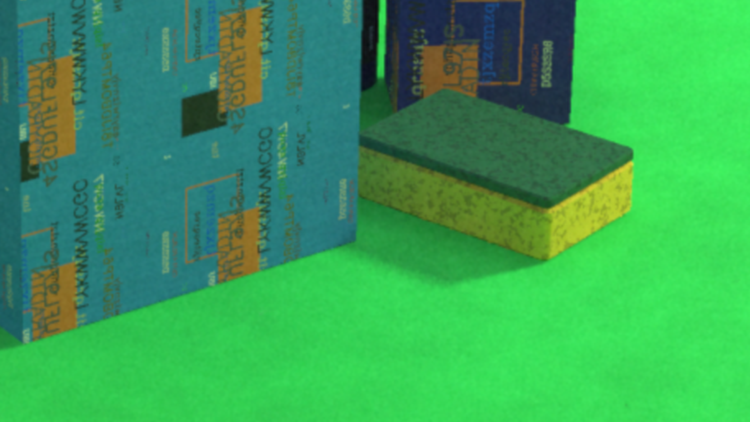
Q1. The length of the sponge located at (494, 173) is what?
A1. Around 0.13 meters

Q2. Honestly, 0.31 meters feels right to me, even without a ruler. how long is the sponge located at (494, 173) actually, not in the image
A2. Around 0.13 meters

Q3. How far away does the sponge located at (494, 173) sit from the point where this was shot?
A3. Around 1.59 meters

